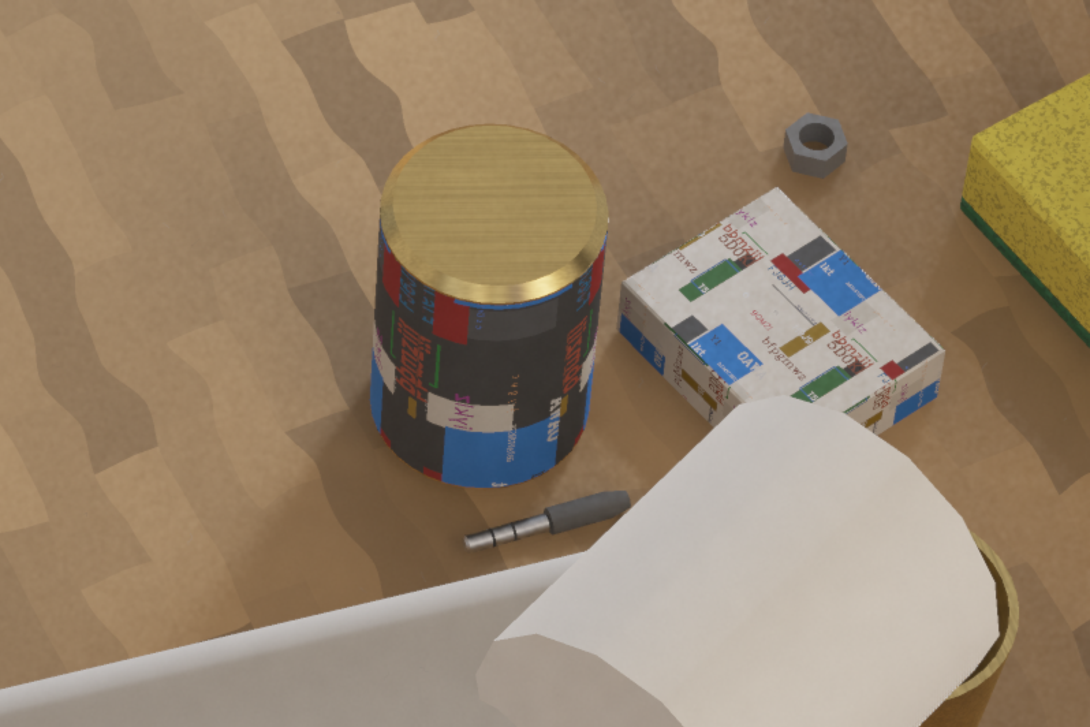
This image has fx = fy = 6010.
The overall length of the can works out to 13 cm.
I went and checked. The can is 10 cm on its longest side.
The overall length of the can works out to 10 cm.
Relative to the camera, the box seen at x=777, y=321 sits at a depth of 160 cm.
